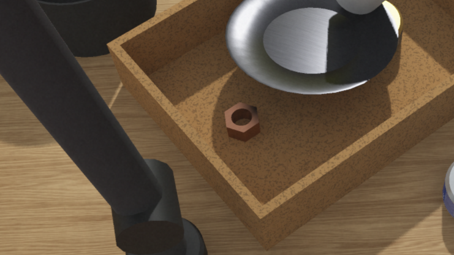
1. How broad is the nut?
3.8 cm.
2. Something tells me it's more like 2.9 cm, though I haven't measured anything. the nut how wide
3.8 cm.
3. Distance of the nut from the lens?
94.2 cm.
